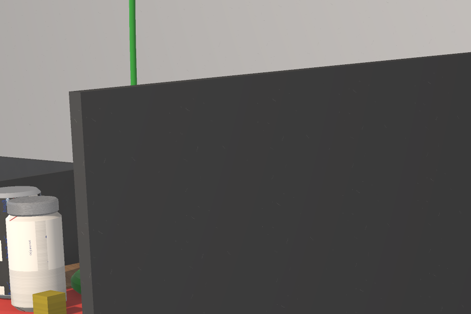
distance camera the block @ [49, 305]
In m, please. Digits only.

1.62

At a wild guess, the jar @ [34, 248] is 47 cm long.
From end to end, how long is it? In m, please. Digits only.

0.11

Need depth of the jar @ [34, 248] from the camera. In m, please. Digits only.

1.65

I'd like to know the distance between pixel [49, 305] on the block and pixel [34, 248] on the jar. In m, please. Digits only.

0.07

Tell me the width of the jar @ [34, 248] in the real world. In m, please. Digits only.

0.06

